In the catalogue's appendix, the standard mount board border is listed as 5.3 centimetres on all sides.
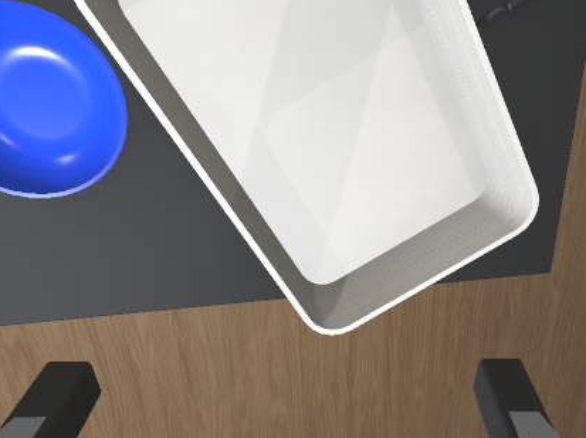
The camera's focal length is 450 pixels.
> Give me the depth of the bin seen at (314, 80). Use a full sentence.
The depth of the bin seen at (314, 80) is 36.7 centimetres.
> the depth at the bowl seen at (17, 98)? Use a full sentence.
The bowl seen at (17, 98) has a depth from the camera of 36.2 centimetres.
